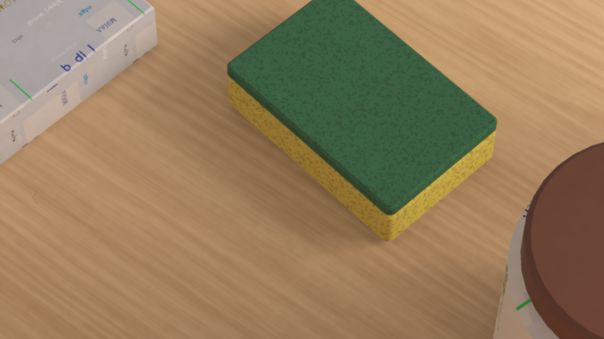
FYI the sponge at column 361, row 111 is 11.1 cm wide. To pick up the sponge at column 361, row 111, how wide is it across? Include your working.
True size: about 11.1 cm (given)
Answer: 11.1 cm
